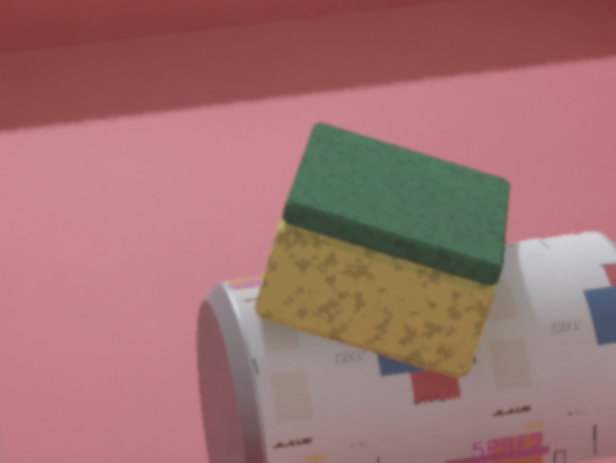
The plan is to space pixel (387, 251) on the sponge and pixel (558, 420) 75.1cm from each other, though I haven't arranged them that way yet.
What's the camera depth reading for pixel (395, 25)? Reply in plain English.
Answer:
Along the camera's viewing axis, pixel (395, 25) is 106.8cm out.
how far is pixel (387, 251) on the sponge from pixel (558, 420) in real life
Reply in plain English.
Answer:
As the crow flies, pixel (387, 251) on the sponge to pixel (558, 420) is 6.3cm.
